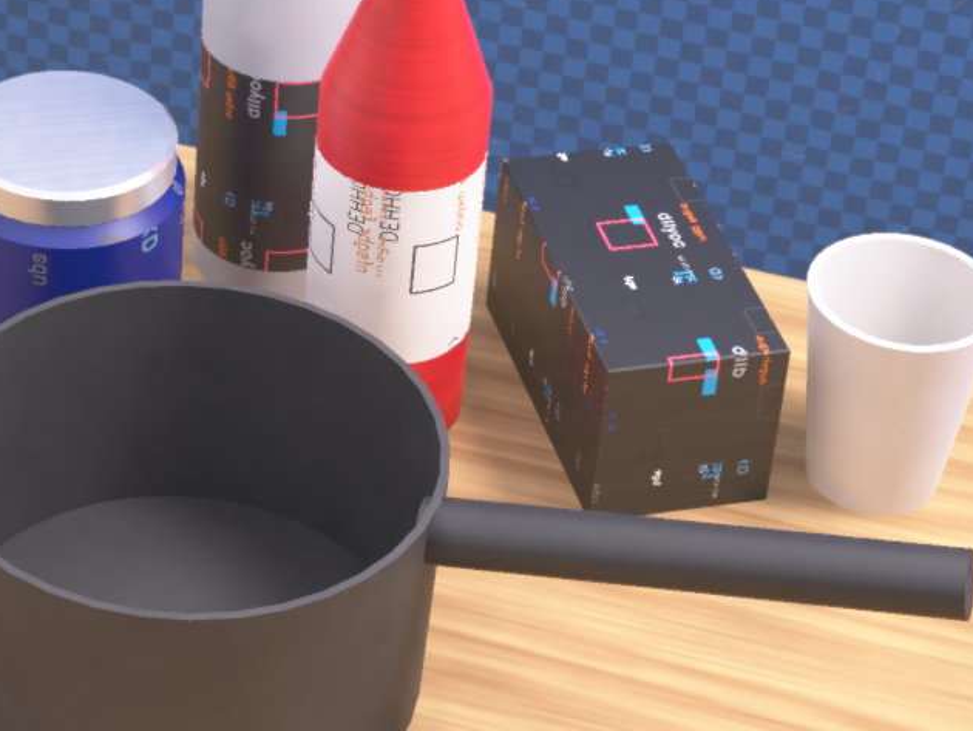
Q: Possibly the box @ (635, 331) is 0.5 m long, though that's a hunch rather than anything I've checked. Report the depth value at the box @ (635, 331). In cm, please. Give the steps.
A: Real size ≈ 14.6 cm
Edges: (556, 155), (721, 504)
Size in pixels = √((721 - 556)² + (504 - 155)²) = 386 px
Focal length ≈ 3620 px
Distance from the camera = focal length × real size / size in pixels = 3620 × 14.6 / 386 = 136.9 cm
